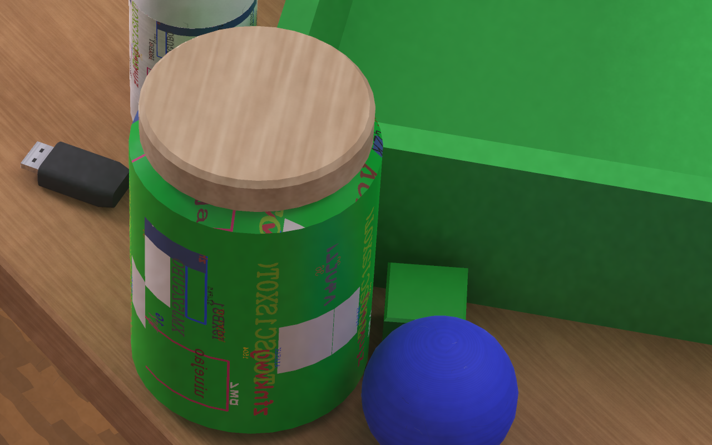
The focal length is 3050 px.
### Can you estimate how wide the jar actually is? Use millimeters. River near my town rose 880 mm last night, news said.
88

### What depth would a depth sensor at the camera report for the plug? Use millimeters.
1200

